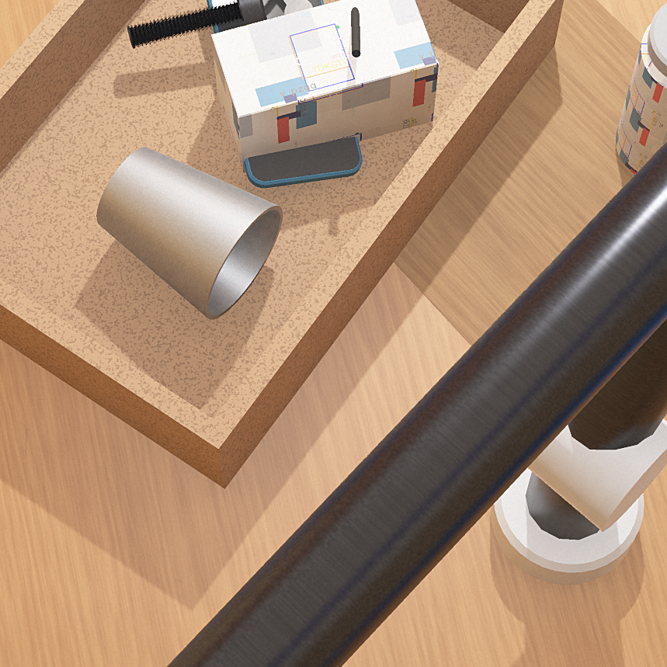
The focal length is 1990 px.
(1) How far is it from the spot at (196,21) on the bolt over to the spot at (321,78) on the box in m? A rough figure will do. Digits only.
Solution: 0.11
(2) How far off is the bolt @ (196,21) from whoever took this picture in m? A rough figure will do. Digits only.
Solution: 1.29
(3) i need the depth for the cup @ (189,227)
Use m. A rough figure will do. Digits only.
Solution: 1.2
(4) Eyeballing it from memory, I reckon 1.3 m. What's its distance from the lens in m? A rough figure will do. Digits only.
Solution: 1.2
